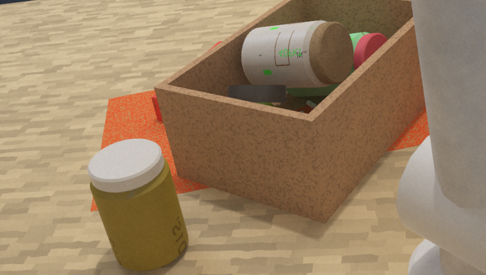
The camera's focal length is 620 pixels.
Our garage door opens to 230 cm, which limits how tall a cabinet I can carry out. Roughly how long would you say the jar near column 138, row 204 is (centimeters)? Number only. 12.7
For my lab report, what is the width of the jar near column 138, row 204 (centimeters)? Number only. 7.3
